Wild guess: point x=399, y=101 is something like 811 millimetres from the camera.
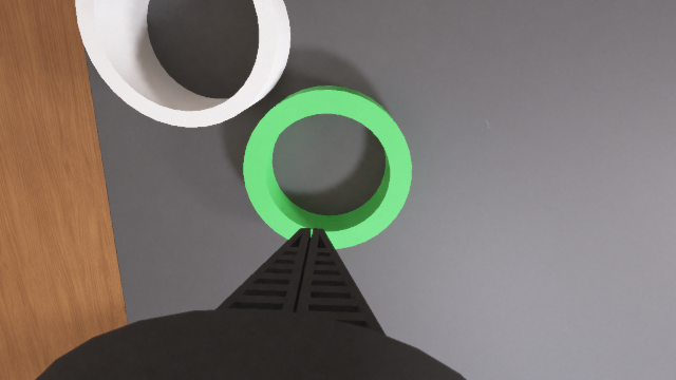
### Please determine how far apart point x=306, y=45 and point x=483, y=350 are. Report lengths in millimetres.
274

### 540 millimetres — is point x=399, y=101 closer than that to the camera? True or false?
True

